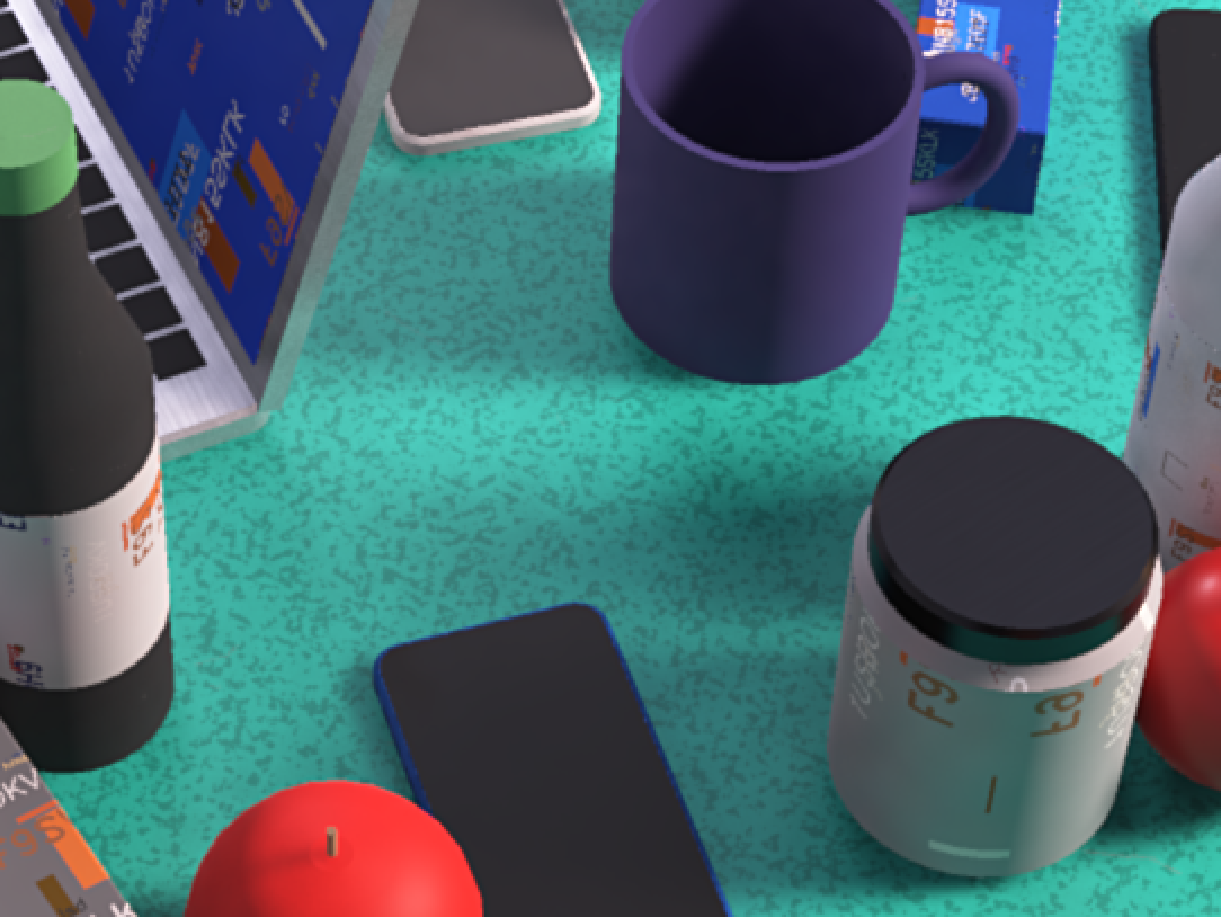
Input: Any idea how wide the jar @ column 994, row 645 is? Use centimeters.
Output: 7.9 cm
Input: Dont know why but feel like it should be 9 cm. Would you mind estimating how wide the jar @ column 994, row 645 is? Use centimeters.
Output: 7.9 cm
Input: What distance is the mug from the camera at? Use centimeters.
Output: 117.6 cm
